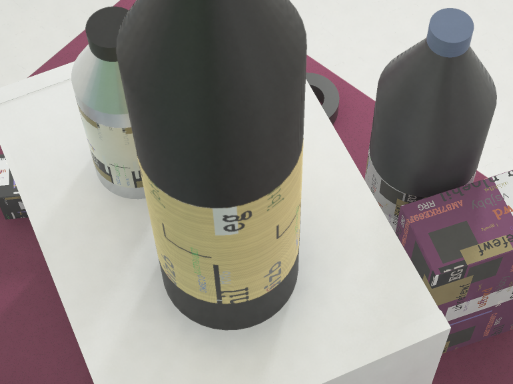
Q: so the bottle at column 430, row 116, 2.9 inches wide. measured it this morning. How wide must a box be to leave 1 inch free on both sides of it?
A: Going by the figure you gave, it's 4.9 inches.
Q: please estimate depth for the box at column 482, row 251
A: Depth: 28 inches.
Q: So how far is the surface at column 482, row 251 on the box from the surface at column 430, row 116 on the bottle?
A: It comes to 3.8 inches.
